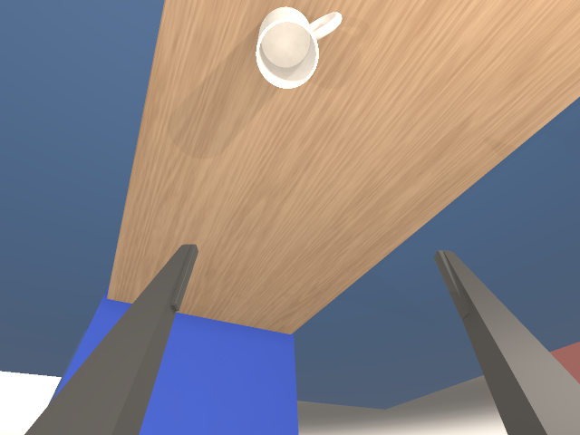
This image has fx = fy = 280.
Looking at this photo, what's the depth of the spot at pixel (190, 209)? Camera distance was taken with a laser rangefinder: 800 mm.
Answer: 800 mm
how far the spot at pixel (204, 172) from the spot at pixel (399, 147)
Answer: About 487 mm
